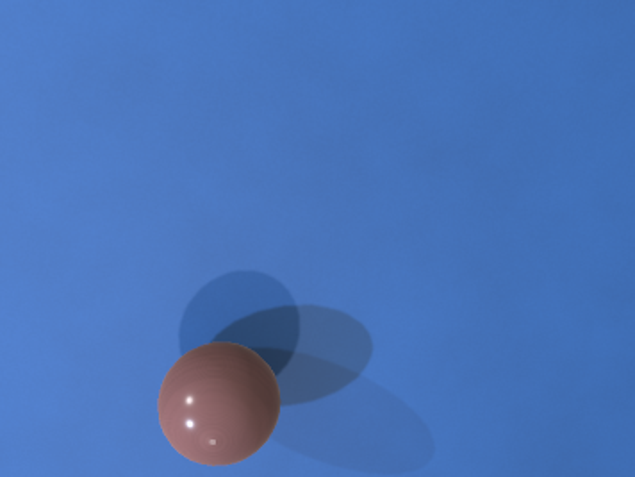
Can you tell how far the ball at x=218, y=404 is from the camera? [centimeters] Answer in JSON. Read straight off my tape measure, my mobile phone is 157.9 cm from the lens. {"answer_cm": 23}
